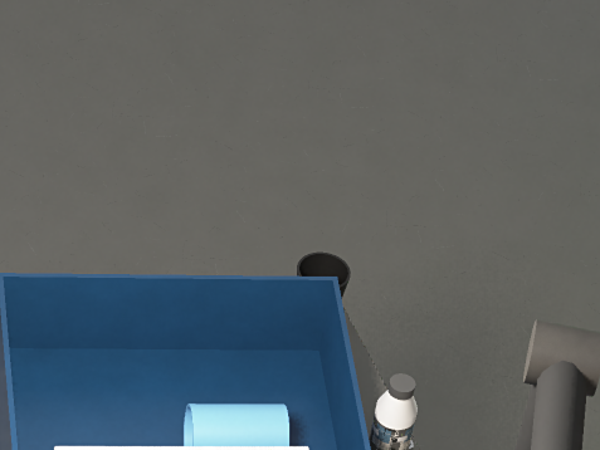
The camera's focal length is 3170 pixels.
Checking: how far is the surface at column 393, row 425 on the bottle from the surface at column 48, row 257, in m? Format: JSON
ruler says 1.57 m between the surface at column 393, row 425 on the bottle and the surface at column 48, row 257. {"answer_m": 1.57}
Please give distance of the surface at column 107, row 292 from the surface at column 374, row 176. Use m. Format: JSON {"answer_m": 1.69}
